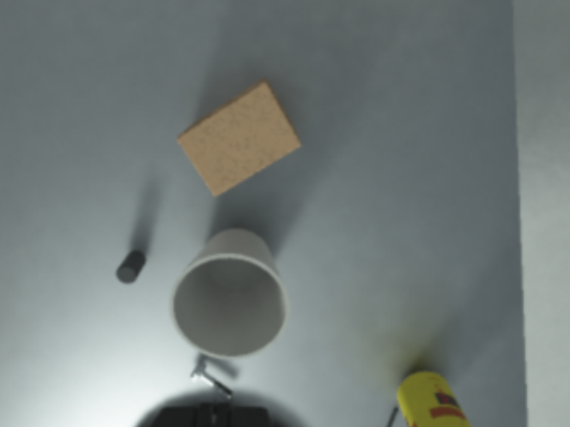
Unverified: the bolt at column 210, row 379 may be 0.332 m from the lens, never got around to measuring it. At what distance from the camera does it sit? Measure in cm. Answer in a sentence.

The depth of the bolt at column 210, row 379 is 45.5 centimetres.

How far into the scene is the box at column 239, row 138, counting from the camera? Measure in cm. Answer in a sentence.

Seen from the camera, the box at column 239, row 138 lies at a depth of 32.1 centimetres.

